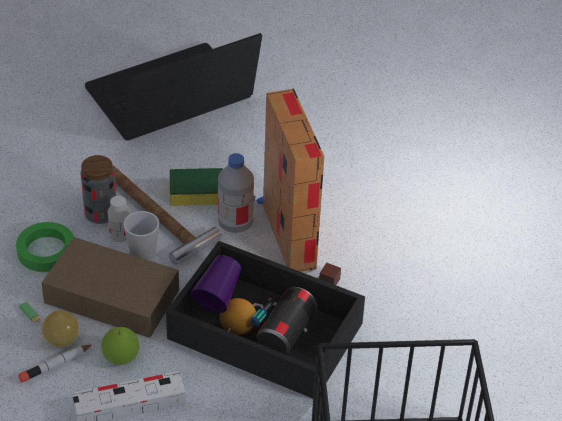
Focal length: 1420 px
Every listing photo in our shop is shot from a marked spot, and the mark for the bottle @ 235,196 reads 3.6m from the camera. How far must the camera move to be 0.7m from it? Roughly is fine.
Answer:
2.9m
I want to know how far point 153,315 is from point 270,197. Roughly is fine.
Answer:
0.5m
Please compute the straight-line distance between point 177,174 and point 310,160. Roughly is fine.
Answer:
0.6m
